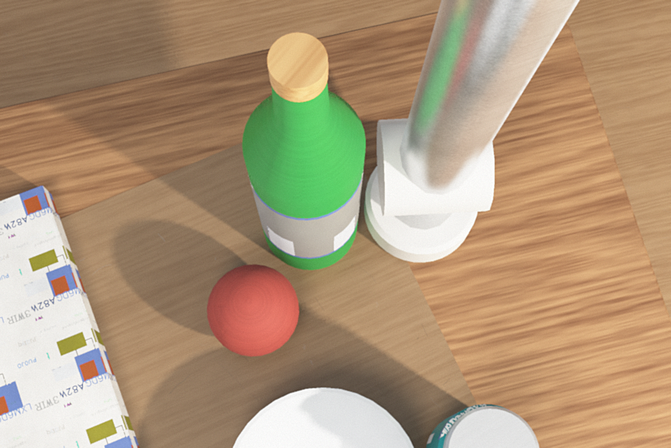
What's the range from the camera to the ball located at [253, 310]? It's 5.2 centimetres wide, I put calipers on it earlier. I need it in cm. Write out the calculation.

True size ≈ 5.2 cm (as stated)
Edge pixels: (207, 310), (298, 310)
Size in pixels = 298 − 207 = 91 px
Focal length ≈ 910 px
Distance from the camera = focal length × true size / size in pixels = 910 × 5.2 / 91 = 52.0 cm
